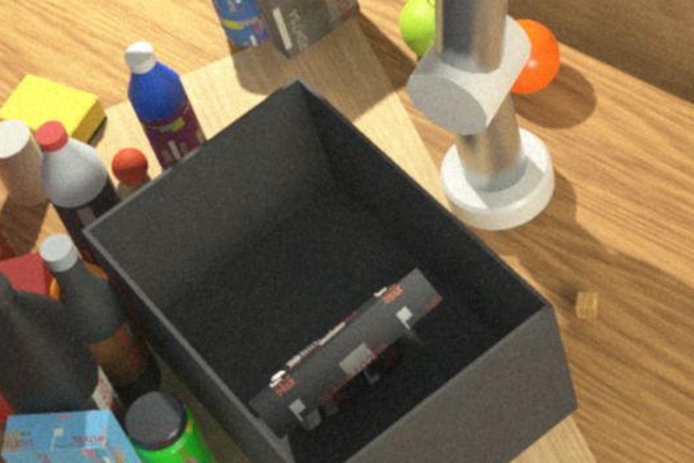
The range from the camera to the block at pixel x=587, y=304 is 184cm.
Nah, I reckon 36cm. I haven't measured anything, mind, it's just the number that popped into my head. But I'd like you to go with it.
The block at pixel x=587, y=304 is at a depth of 184cm.
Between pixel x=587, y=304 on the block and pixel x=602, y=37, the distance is 53cm.
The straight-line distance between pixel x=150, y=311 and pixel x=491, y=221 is 36cm.
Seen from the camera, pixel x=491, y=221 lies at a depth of 192cm.
